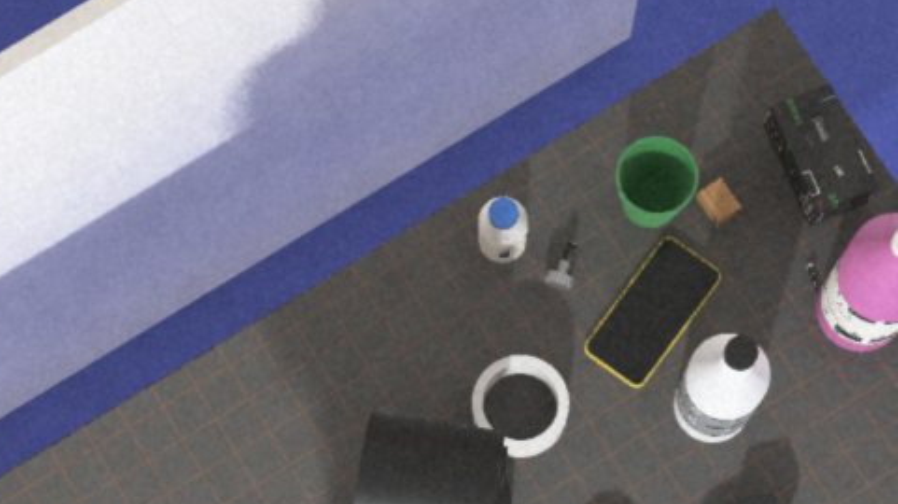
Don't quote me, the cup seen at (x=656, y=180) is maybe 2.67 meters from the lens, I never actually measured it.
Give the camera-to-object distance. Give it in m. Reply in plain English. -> I'd say 2.58 meters.
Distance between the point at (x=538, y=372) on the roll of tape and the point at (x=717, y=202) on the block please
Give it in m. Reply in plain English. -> Looks like 0.25 meters.
